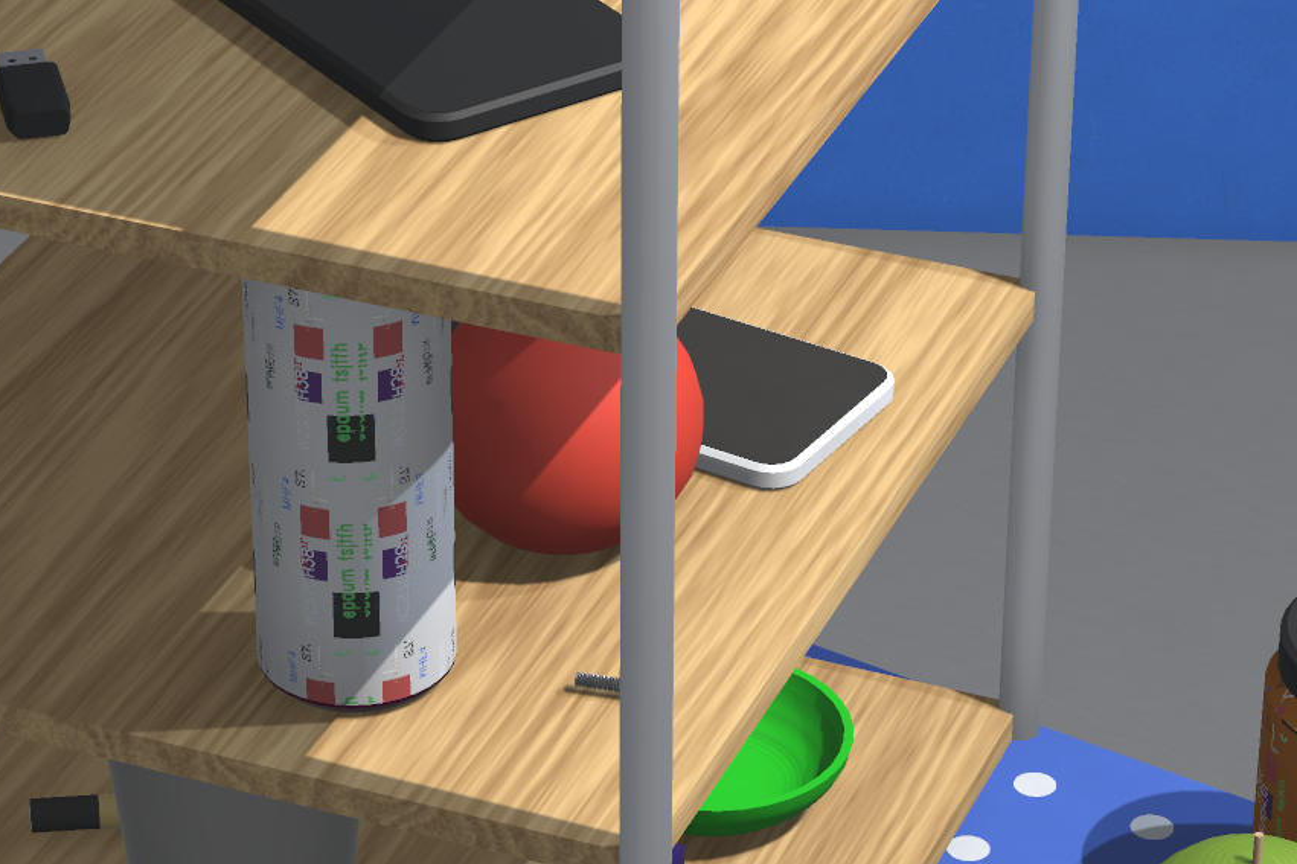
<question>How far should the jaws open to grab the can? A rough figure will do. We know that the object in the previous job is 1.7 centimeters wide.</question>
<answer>That'd be about 5 centimeters.</answer>
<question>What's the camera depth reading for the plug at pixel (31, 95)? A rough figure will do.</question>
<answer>Roughly 126 centimeters.</answer>
